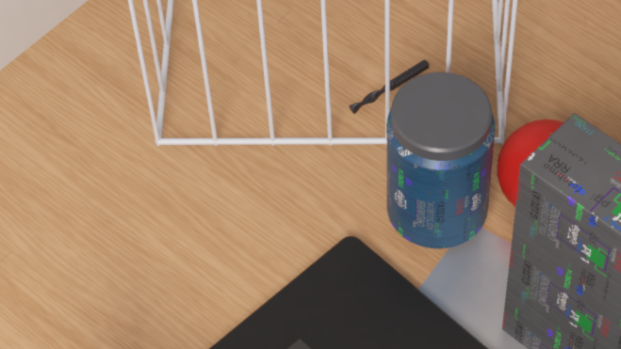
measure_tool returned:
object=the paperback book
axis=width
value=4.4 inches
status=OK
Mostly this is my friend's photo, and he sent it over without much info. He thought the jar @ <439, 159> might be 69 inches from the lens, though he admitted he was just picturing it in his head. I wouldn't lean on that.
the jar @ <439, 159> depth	50 inches
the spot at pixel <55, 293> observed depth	53.8 inches
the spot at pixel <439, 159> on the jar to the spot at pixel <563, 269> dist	5.4 inches
